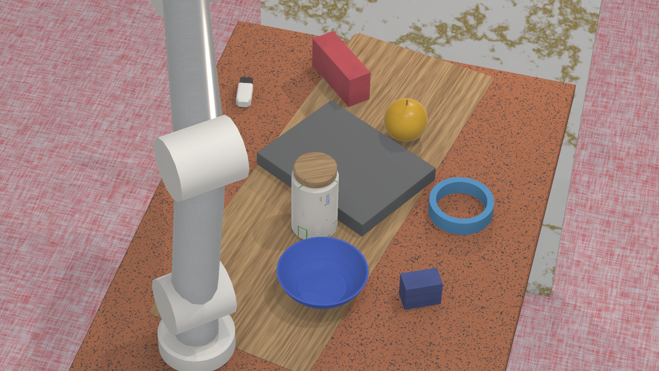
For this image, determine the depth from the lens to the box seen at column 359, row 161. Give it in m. 2.5
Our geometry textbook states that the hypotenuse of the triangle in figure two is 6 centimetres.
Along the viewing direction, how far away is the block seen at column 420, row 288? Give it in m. 2.31
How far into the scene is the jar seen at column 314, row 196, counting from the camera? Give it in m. 2.34
